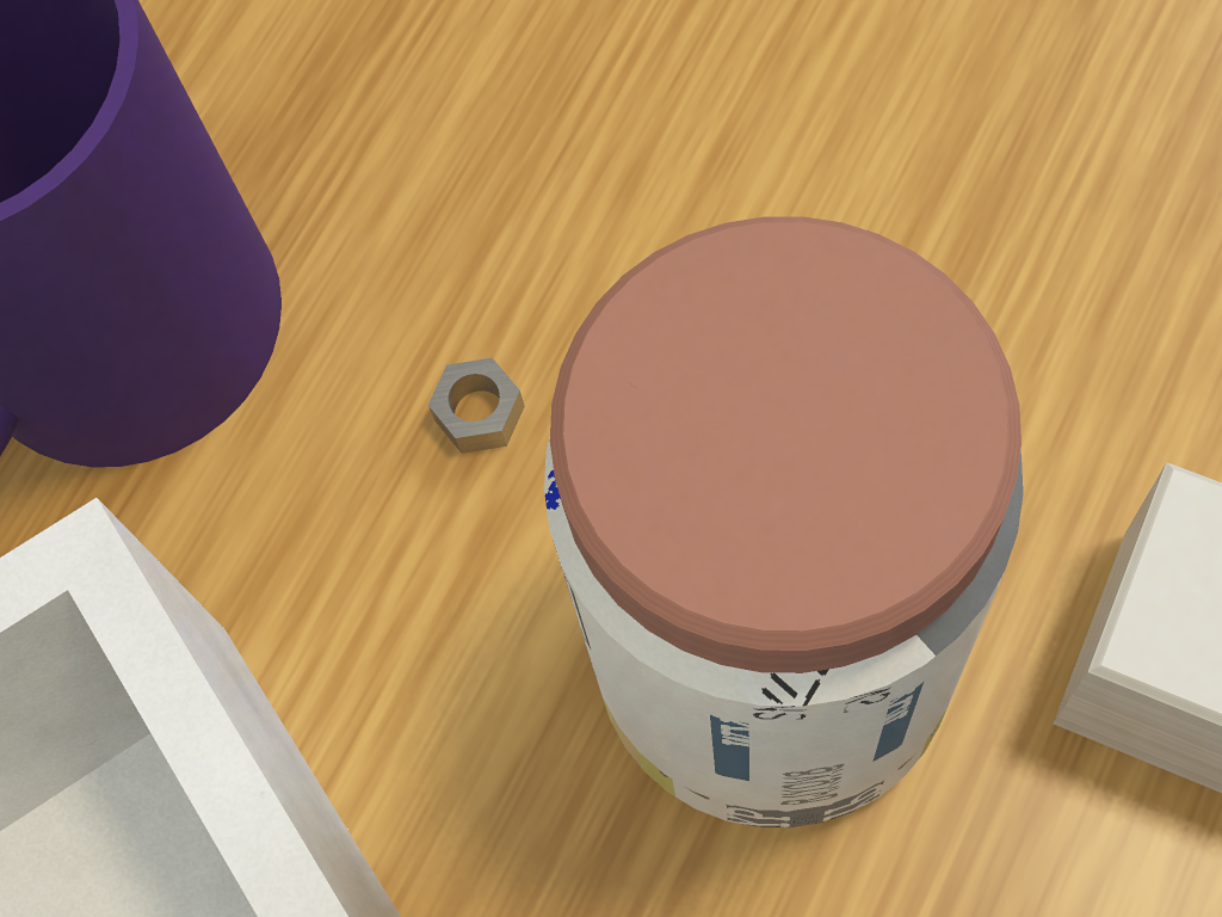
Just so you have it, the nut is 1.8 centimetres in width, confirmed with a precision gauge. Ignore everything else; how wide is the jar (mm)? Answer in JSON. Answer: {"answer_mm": 64}
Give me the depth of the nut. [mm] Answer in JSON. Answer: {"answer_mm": 362}
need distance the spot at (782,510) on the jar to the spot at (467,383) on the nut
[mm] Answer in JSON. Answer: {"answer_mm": 144}
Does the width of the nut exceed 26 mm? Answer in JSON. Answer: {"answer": false}
